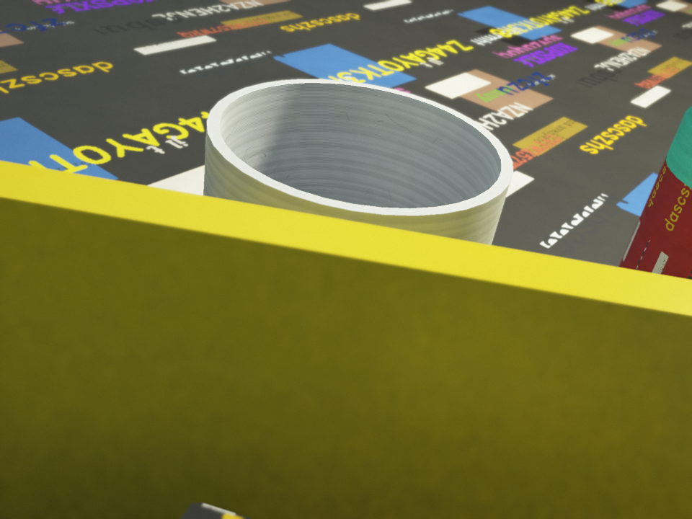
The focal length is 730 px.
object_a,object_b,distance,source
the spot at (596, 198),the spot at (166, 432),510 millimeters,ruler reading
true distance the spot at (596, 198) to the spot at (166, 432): 510 millimeters
